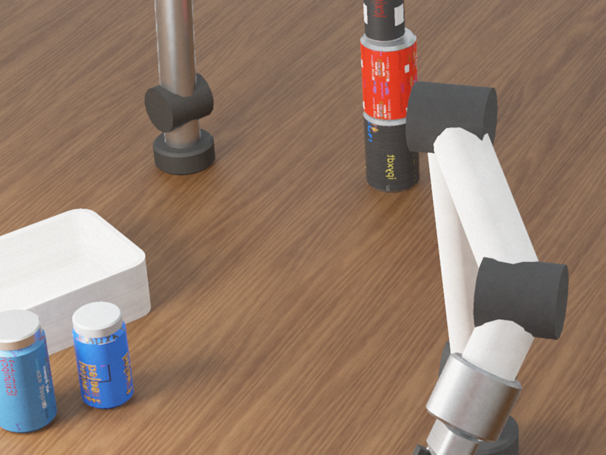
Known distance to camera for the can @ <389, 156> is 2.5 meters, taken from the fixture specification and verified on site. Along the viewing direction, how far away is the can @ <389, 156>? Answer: 2.5 meters.
